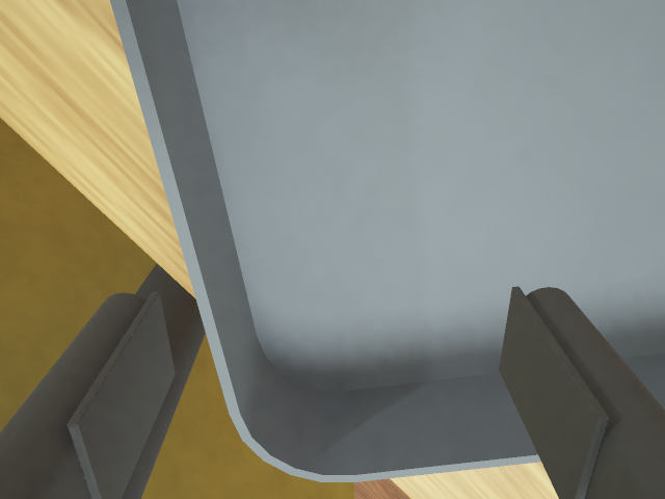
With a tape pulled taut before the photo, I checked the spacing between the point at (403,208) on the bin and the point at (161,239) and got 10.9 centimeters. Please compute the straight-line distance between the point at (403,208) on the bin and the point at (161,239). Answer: 10.9 centimeters
